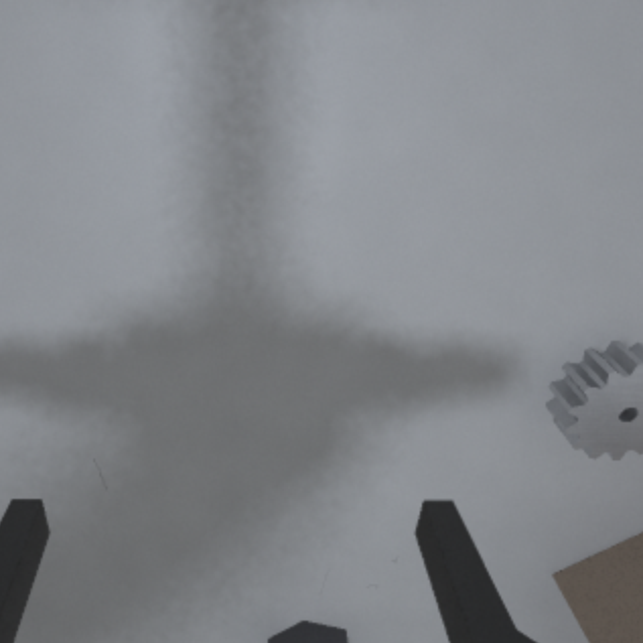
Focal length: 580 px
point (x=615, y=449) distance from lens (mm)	223
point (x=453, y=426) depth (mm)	229
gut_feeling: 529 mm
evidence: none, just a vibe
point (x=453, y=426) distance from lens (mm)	229
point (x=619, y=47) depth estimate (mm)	171
